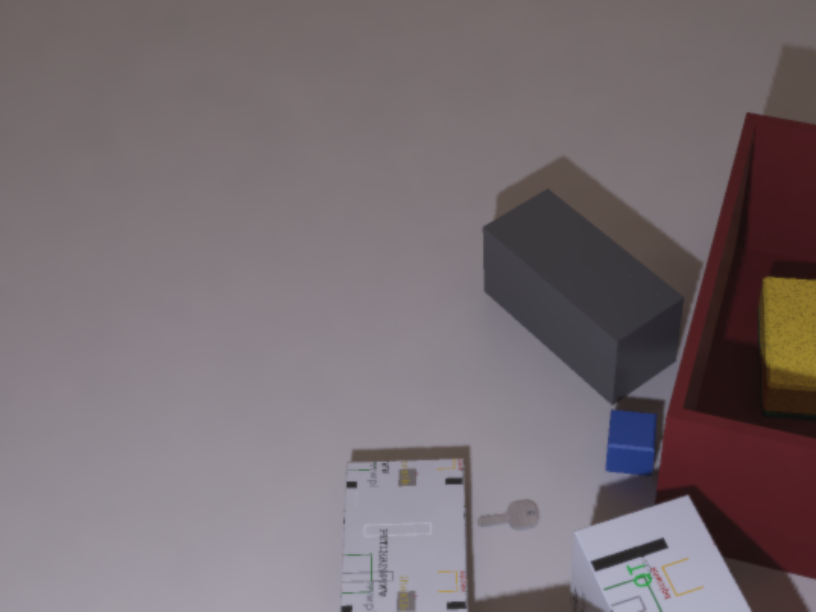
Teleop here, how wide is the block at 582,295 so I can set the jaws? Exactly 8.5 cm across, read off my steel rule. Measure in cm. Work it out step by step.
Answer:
Actual span = 8.5 cm (as stated)
There's nothing to calculate: the width is 8.5 cm.
